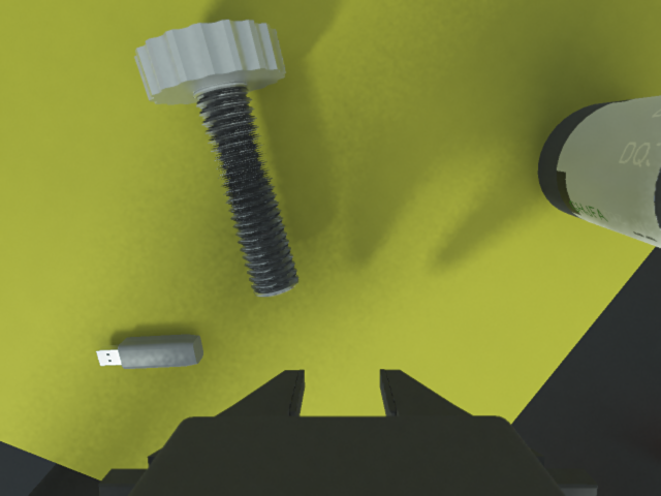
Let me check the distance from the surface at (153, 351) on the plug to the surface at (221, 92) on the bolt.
About 12.7 cm.

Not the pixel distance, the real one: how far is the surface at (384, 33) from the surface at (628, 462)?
approx 159.2 cm

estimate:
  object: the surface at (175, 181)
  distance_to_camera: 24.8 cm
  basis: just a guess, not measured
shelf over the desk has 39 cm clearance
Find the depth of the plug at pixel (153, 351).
It's about 18 cm away.

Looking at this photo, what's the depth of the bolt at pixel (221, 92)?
Around 12.4 cm.

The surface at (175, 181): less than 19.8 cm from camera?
yes

